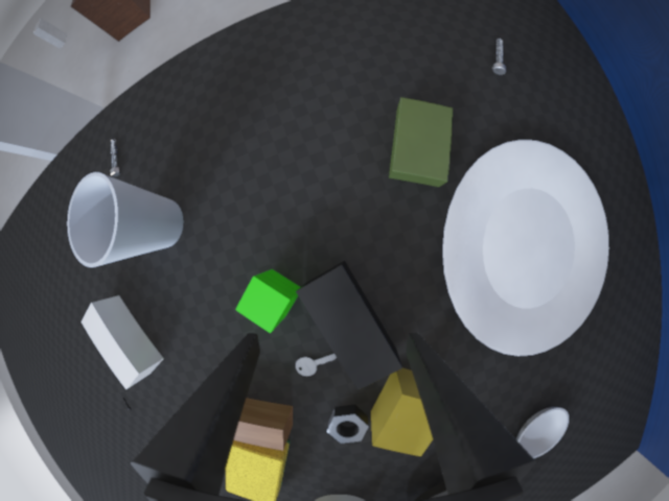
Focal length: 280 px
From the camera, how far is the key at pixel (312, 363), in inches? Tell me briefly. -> I'd estimate 10.8 in.
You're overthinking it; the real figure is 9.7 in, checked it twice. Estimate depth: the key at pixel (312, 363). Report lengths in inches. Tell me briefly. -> The camera is 9.7 in from the key at pixel (312, 363).
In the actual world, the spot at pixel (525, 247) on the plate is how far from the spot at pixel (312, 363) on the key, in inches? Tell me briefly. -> Straight line: 8.9 in.
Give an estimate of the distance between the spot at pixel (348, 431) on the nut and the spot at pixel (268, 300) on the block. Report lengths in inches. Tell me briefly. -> I get 6.4 in.
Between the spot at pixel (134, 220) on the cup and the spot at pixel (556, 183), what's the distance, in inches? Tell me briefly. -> It comes to 14.5 in.
